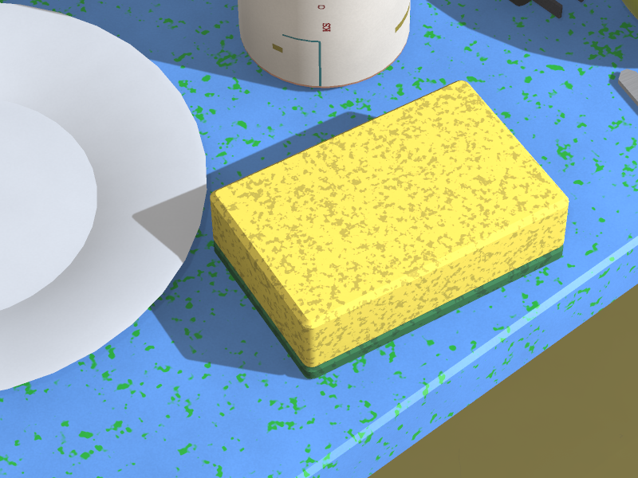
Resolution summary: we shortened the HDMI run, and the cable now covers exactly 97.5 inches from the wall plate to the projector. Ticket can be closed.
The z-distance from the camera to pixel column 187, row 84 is 32.9 inches.
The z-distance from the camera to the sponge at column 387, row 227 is 29.5 inches.
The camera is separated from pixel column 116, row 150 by 31.7 inches.
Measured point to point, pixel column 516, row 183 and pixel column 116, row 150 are 5.9 inches apart.
